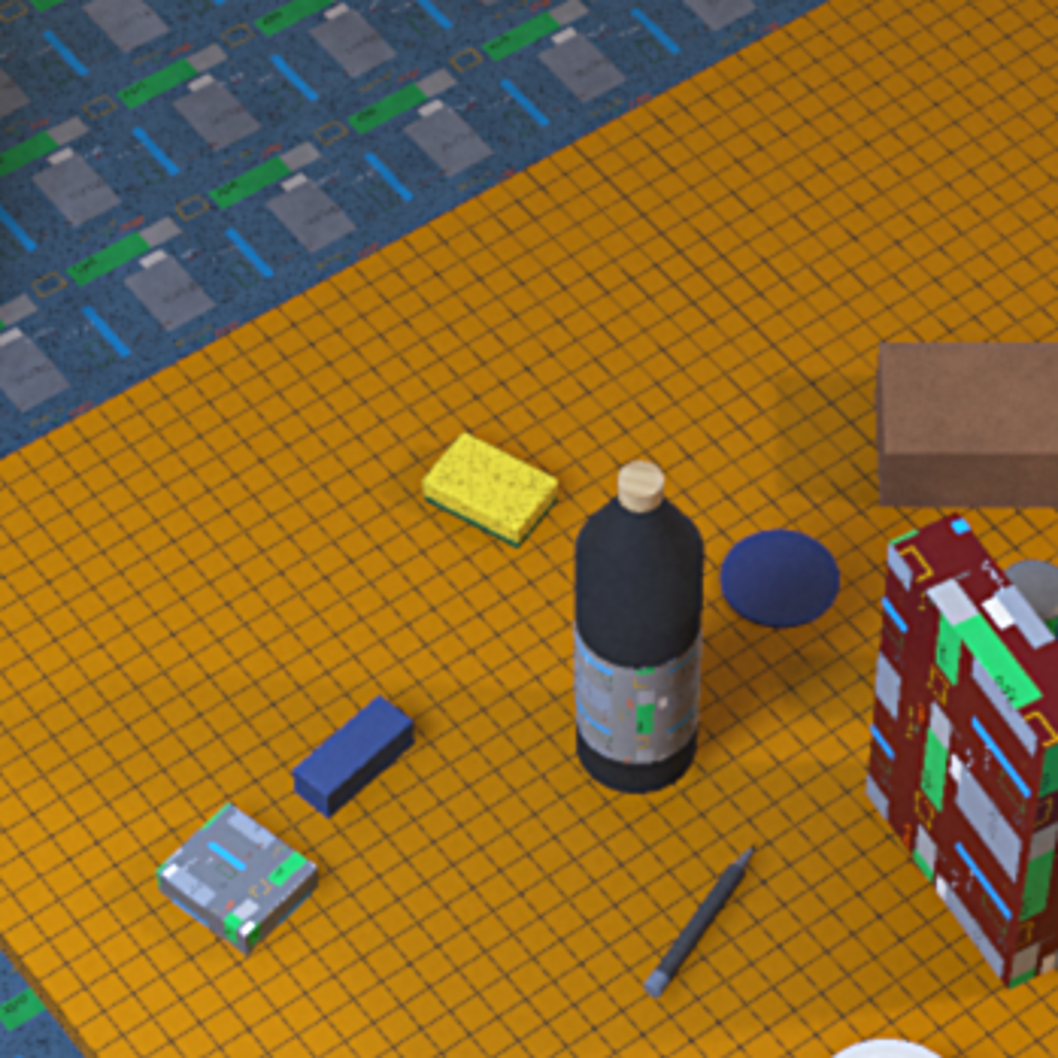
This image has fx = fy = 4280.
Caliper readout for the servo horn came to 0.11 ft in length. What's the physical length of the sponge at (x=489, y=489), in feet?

0.3

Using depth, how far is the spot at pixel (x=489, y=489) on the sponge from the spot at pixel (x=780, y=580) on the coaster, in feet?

0.7

